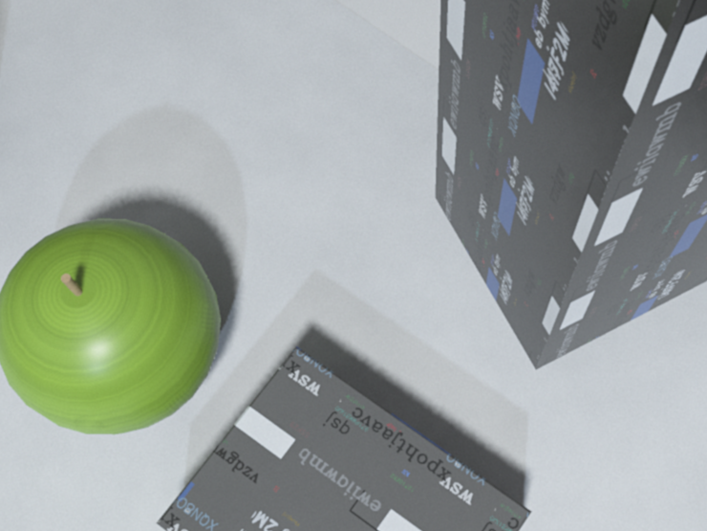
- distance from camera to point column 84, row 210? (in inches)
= 14
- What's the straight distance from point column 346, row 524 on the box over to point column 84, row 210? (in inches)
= 5.9
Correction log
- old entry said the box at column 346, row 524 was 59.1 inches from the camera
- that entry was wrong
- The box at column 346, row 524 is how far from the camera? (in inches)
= 11
